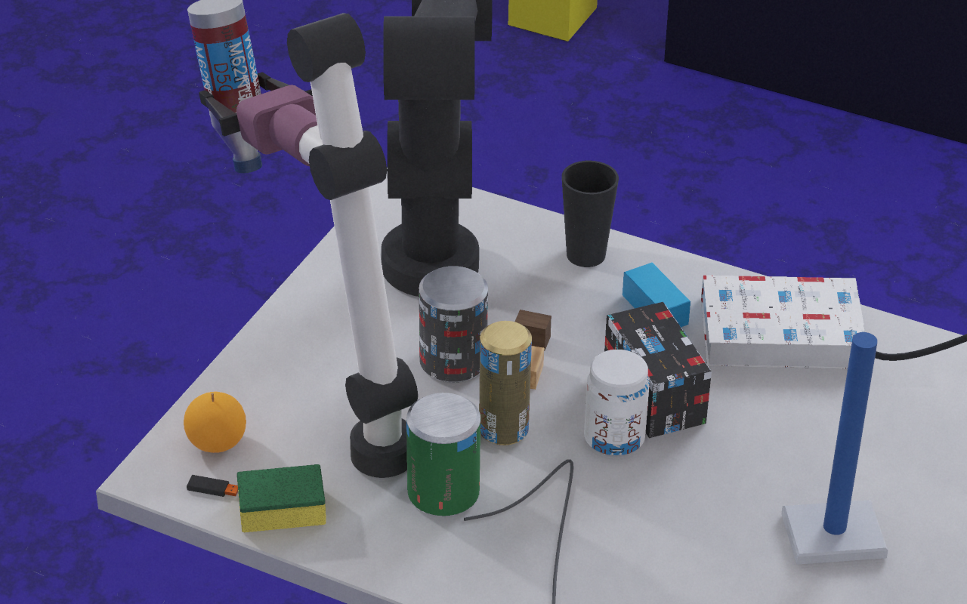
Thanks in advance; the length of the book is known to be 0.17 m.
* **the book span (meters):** 0.17
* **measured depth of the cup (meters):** 2.4
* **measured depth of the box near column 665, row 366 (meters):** 2.22
